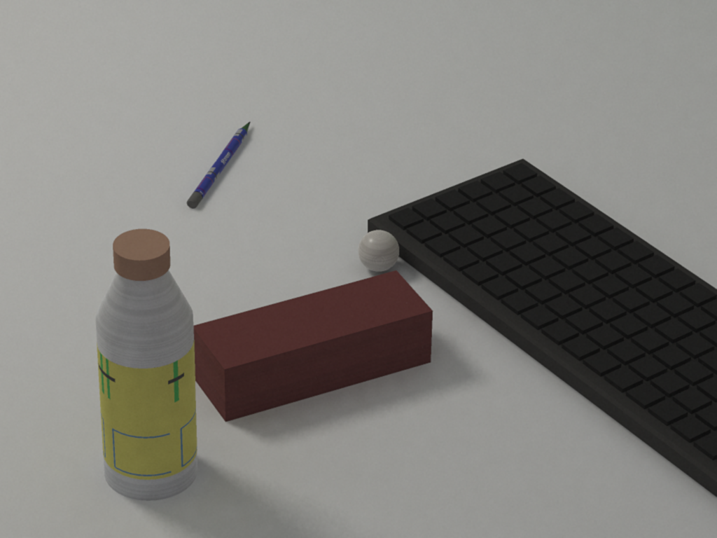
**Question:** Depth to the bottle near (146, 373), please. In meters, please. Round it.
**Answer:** 1.3 m

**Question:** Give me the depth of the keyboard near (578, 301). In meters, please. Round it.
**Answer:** 1.4 m

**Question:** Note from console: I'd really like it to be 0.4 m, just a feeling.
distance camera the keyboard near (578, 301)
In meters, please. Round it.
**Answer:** 1.4 m

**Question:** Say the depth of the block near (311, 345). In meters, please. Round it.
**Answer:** 1.4 m

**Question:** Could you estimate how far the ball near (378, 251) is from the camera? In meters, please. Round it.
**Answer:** 1.5 m

